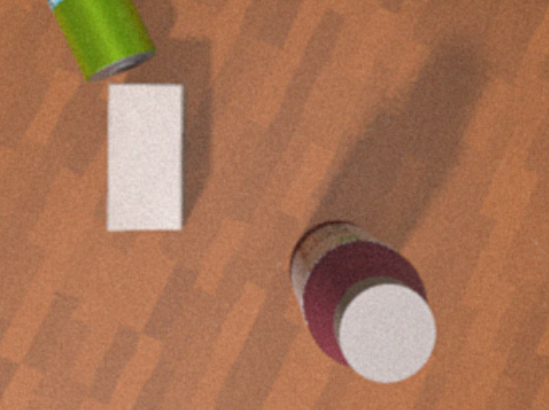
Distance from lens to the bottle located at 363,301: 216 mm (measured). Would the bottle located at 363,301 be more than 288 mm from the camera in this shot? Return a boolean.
False
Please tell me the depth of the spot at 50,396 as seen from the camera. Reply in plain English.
Along the camera's viewing axis, the spot at 50,396 is 331 mm out.
